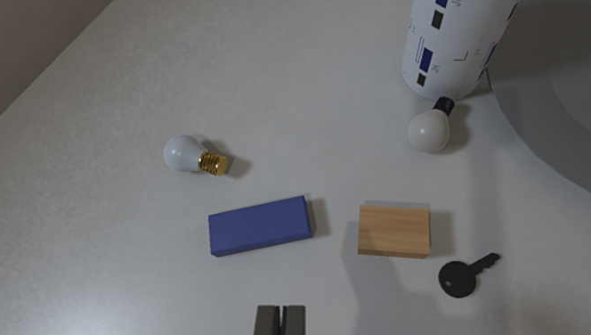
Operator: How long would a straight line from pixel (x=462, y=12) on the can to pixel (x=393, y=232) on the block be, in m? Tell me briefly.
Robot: I'd say 0.146 m.
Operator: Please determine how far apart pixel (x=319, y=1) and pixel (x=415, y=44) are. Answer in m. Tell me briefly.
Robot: About 0.143 m apart.
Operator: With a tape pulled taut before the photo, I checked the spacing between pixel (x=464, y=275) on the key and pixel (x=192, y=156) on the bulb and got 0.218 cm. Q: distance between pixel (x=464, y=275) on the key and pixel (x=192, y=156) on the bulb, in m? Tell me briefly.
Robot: Roughly 0.218 m. The 0.218 cm figure must have the wrong number or unit.
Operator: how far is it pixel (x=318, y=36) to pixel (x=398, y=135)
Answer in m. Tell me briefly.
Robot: roughly 0.128 m
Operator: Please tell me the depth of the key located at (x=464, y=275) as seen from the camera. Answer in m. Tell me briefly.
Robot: Close to 0.258 m.
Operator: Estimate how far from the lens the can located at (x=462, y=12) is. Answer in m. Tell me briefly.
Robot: It's about 0.22 m away.
